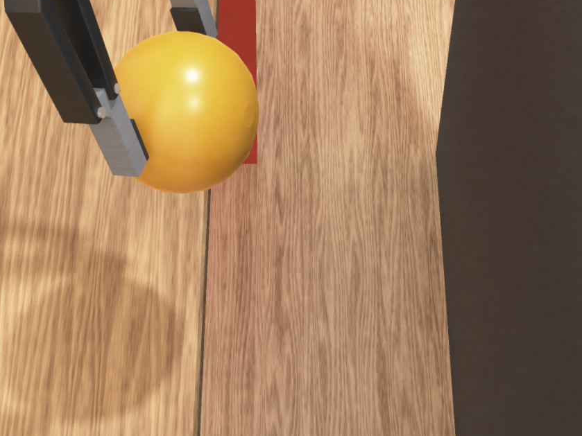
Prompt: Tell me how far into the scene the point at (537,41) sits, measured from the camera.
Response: Around 118.5 cm.

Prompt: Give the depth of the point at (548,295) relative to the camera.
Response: Around 113.1 cm.

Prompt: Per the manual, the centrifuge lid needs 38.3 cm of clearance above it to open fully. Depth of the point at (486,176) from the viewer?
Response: Around 147.6 cm.

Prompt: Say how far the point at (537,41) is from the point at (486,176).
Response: Around 30.5 cm.

